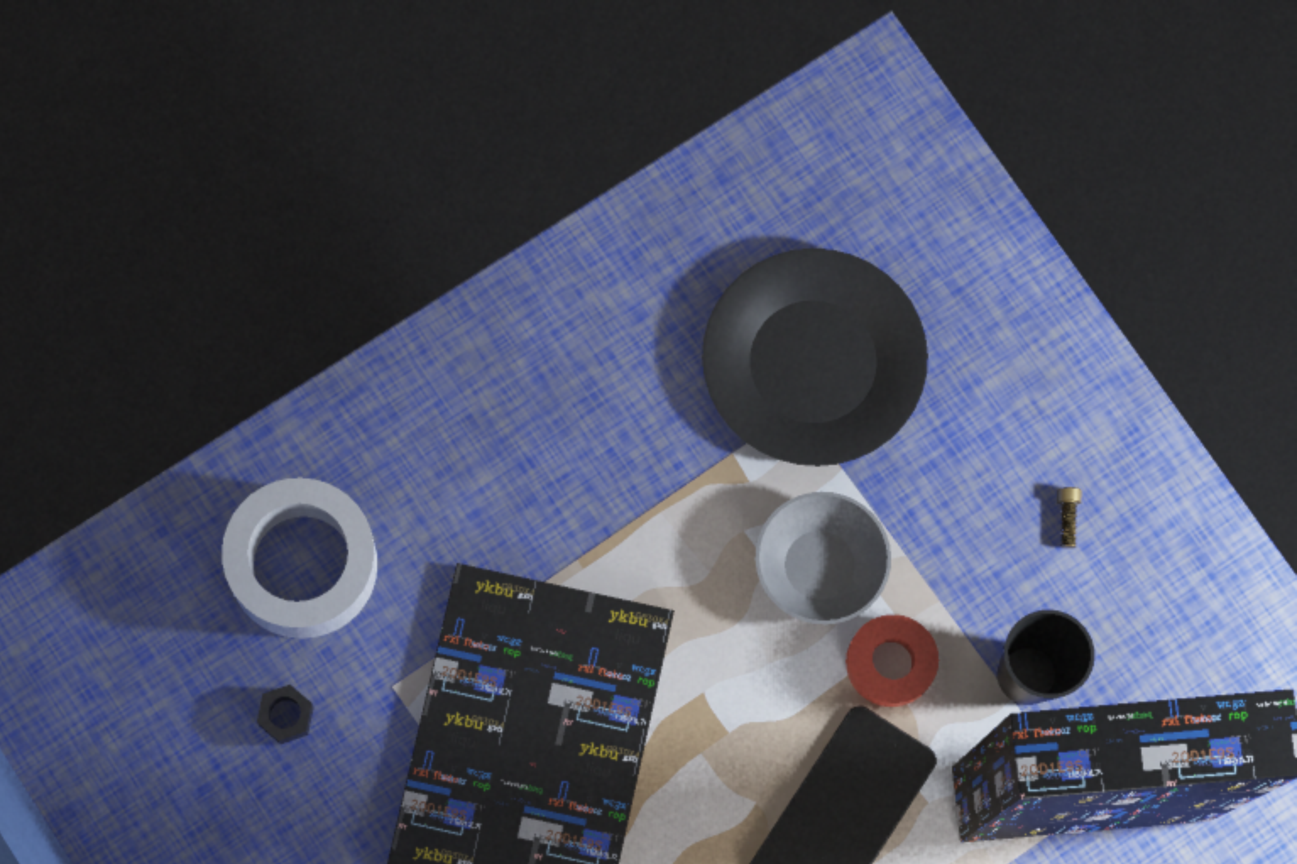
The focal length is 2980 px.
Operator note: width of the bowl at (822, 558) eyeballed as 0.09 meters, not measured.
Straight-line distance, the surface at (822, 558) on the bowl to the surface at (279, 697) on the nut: 0.43 meters.
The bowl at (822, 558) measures 0.1 meters across.
